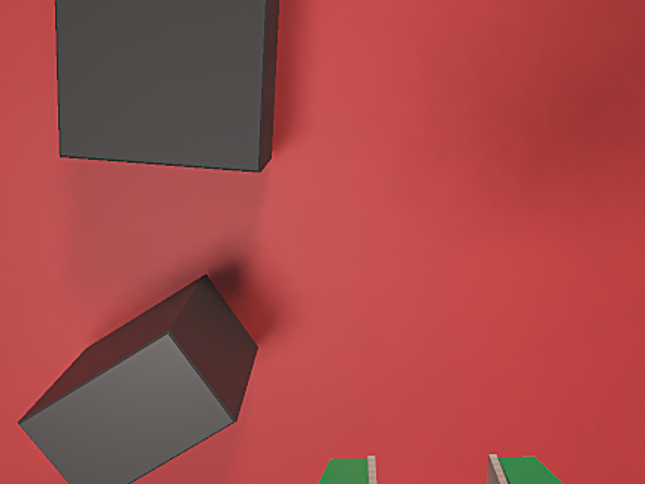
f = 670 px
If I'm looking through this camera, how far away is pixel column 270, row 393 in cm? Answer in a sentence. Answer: Seen from the camera, pixel column 270, row 393 lies at a depth of 28.8 cm.
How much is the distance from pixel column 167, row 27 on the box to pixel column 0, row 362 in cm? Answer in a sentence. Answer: From pixel column 167, row 27 on the box to pixel column 0, row 362 it is 16.2 cm.
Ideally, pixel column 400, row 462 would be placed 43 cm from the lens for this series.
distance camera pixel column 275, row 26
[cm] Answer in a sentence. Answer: The distance from the camera to pixel column 275, row 26 is 24.1 cm.
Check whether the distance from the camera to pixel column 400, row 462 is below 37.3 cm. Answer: yes
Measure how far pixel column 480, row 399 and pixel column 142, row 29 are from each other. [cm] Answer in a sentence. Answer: A string stretched from pixel column 480, row 399 to pixel column 142, row 29 would measure 19.7 cm.
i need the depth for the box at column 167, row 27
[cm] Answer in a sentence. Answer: The distance from the camera to the box at column 167, row 27 is 21.4 cm.
